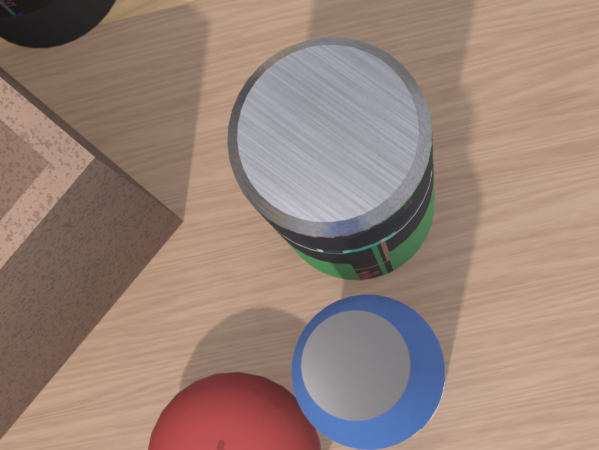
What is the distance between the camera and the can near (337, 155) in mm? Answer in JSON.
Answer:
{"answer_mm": 329}
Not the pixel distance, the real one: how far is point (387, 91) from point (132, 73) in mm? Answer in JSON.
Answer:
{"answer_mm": 180}
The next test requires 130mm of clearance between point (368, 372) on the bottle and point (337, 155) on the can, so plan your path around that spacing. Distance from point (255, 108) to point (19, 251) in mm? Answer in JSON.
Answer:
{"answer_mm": 91}
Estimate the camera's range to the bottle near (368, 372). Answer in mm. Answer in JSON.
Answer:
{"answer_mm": 285}
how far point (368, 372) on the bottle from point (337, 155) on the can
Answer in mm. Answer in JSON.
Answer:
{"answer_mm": 76}
